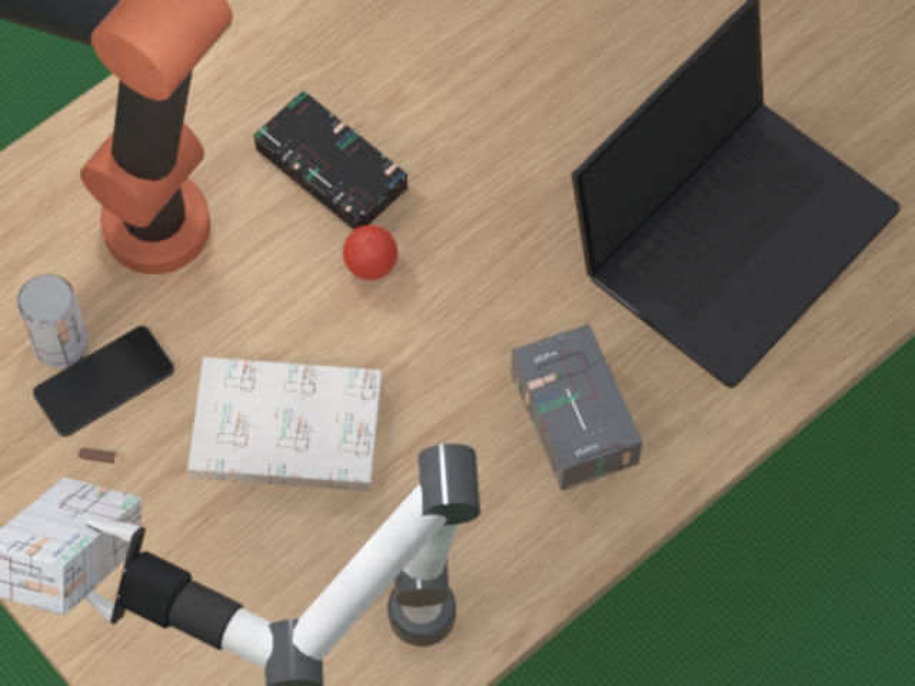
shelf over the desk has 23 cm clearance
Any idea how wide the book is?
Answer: 15 cm
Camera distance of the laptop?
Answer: 288 cm
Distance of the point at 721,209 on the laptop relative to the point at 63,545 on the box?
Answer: 95 cm
